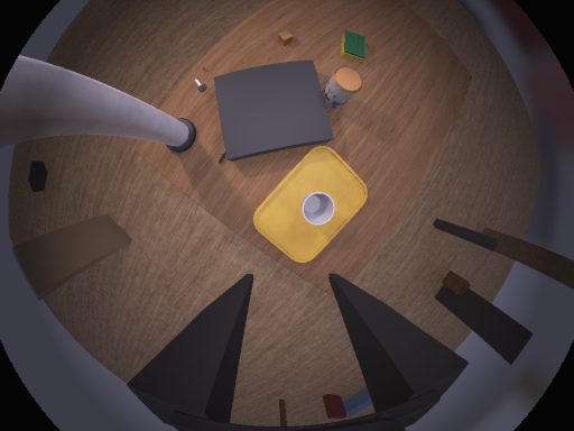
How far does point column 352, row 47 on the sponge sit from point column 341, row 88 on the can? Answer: 0.222 m
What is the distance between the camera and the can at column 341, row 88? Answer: 0.324 m
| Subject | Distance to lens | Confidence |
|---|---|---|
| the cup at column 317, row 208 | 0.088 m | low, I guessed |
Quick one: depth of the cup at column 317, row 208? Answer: 0.484 m
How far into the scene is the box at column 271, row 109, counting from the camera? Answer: 0.387 m
